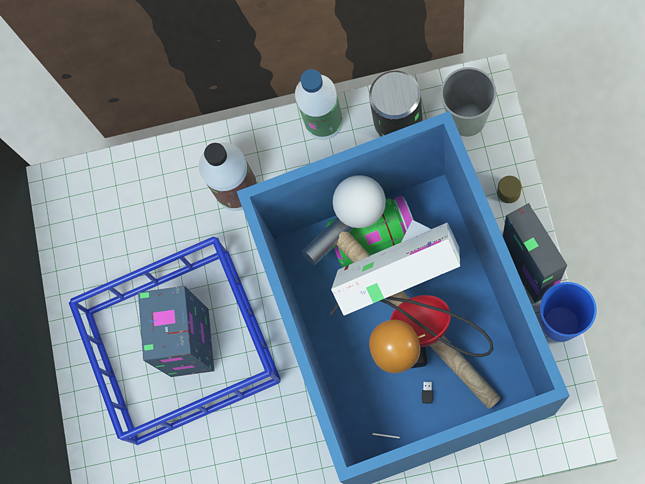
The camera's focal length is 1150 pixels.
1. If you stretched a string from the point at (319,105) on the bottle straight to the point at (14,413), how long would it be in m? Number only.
0.59
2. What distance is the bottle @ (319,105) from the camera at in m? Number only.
1.64
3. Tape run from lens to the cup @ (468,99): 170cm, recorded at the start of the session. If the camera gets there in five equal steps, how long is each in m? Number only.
0.34
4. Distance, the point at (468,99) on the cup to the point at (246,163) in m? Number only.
0.35
